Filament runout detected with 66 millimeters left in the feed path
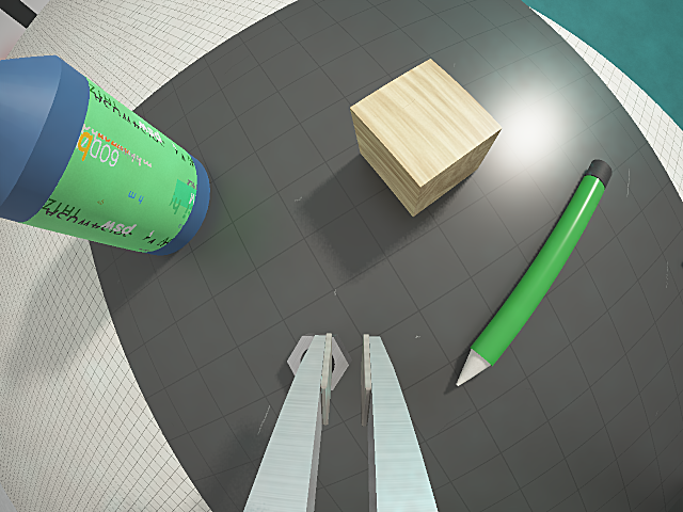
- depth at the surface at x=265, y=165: 180 millimeters
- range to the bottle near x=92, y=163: 95 millimeters
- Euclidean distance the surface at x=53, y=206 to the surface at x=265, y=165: 116 millimeters
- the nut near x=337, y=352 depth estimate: 147 millimeters
